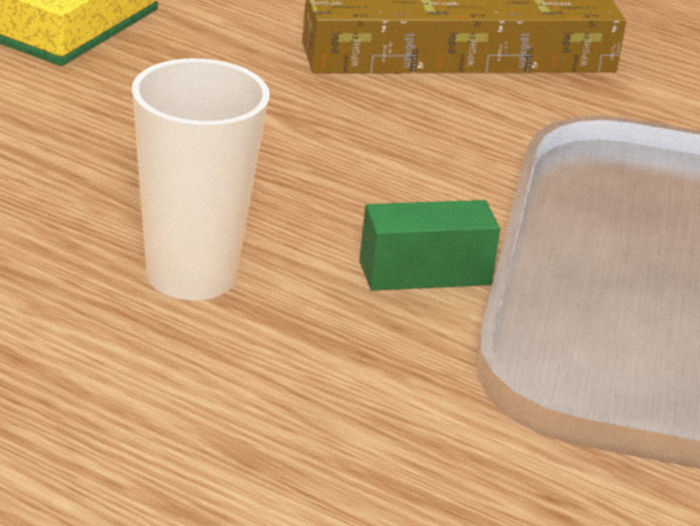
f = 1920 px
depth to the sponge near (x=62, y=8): 1.15 metres.
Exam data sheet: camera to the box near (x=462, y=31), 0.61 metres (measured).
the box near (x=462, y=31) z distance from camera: 0.61 metres.
